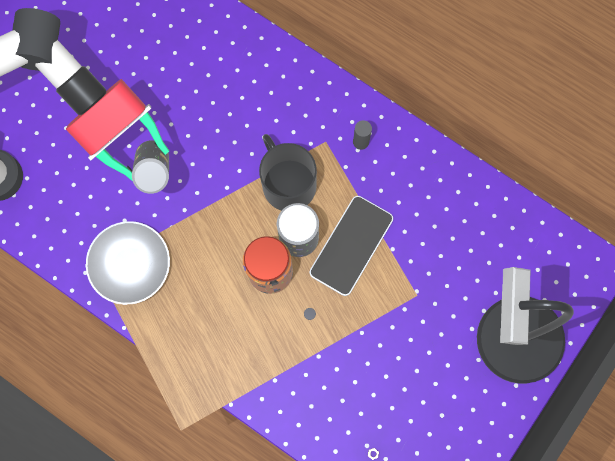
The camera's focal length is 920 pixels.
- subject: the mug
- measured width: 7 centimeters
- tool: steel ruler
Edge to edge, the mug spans 7 centimeters.
